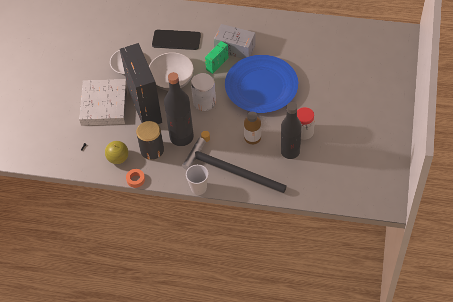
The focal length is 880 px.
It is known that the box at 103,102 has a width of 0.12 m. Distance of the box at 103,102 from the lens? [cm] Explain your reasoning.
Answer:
Physical span = 12.0 cm (from the question)
Edge pixels: (80, 103), (126, 101)
Span in pixels = sqrt((126 - 80)^2 + (103 - 101)^2) = 46 px
Depth = focal length * physical span / span in pixels = 880 * 12.0 / 46 = 229.6 cm
